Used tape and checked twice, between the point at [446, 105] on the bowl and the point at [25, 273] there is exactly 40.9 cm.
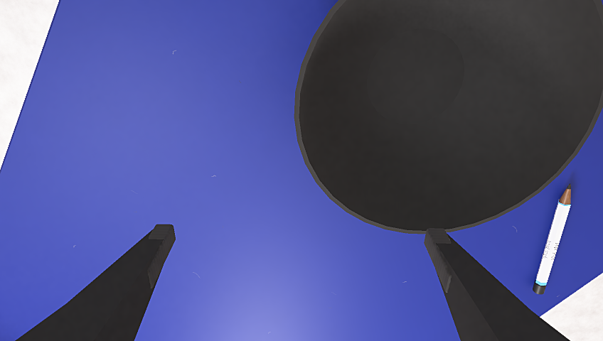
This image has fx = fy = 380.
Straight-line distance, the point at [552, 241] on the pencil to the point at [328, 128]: 23.6 cm.
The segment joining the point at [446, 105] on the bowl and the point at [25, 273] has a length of 40.9 cm.
